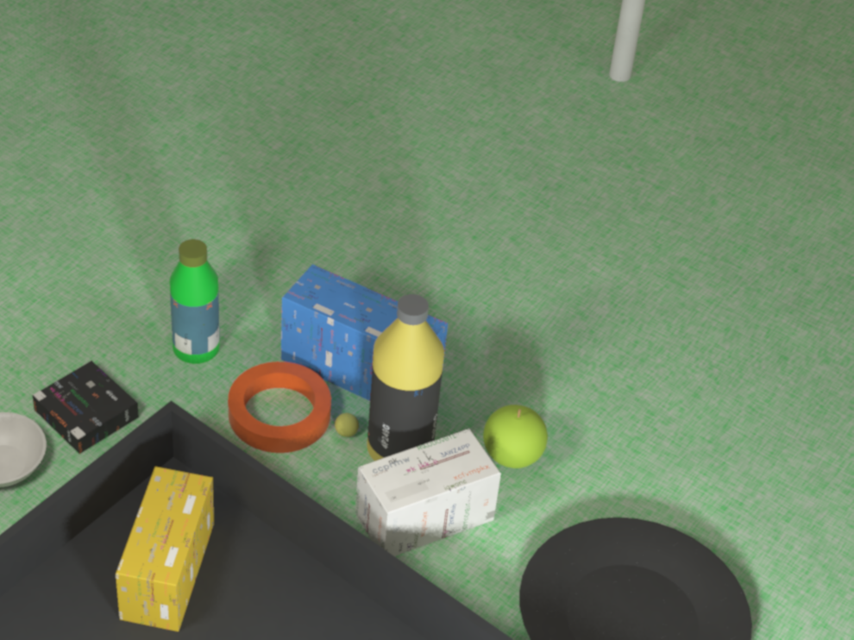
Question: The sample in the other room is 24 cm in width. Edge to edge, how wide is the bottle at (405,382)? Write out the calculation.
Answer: Distance ≈ 171.9 cm
Opposite edges: (372, 376), (441, 381)
Span in the image = √((441 − 372)² + (381 − 376)²) = 69 px
Focal length ≈ 1740 px
Physical span = distance × span in the image / focal length = 171.9 × 69 / 1740 = 6.8 cm
